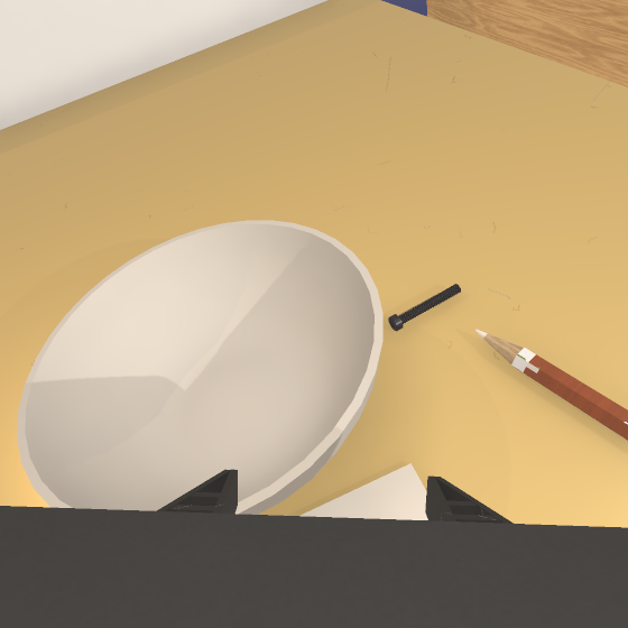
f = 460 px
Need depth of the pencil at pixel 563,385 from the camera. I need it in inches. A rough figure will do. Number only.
7

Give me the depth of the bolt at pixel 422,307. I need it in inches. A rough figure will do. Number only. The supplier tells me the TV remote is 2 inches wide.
9

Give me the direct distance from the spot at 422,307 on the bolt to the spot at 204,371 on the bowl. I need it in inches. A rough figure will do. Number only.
4

